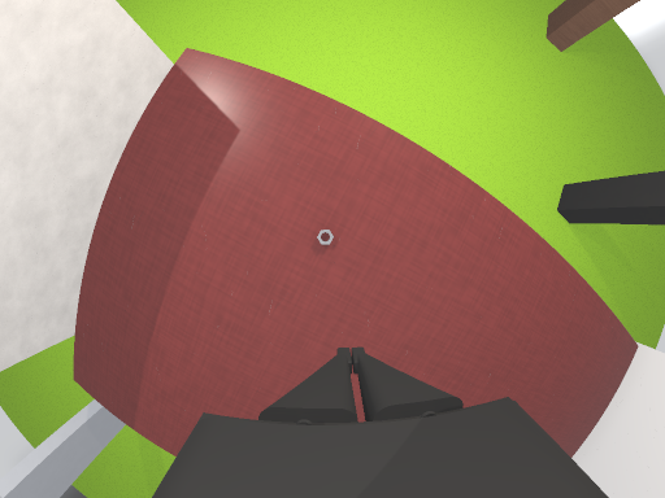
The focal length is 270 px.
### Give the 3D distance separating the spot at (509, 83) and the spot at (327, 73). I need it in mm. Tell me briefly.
Roughly 1089 millimetres.

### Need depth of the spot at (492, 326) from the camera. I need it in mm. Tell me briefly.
Roughly 387 millimetres.

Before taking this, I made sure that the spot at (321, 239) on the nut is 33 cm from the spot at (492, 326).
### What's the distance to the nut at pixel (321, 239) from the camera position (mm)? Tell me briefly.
Depth: 373 millimetres.

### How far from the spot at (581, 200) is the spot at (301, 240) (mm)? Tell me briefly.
Straight line: 1623 millimetres.

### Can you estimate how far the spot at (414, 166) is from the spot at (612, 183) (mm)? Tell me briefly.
1434 millimetres

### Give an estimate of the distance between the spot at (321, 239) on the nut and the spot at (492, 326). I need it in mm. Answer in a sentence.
It comes to 330 millimetres.

